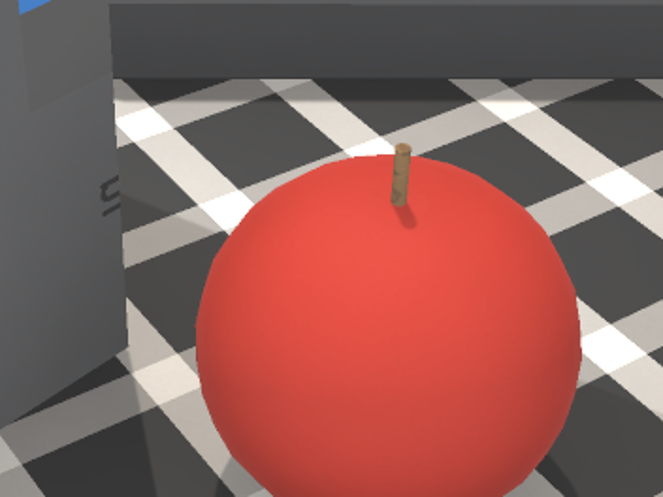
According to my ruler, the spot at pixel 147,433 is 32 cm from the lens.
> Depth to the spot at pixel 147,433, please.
32 cm
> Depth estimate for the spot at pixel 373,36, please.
41.8 cm
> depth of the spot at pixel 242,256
27.8 cm
